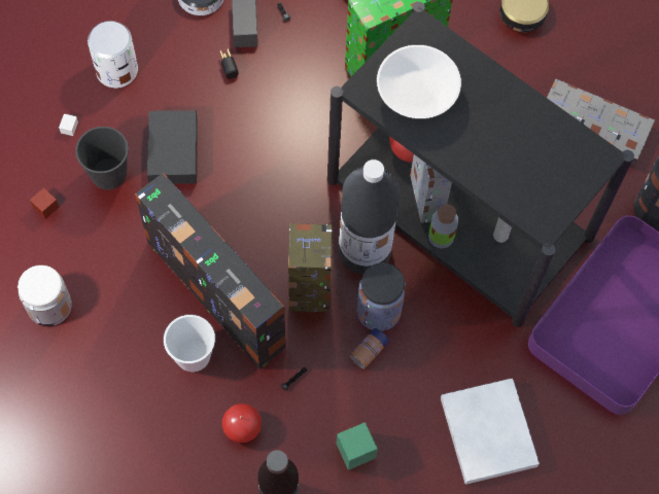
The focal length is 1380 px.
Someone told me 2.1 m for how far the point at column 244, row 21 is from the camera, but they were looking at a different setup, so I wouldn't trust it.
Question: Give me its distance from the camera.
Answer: Roughly 2.45 m.

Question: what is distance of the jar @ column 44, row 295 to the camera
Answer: Close to 2.18 m.

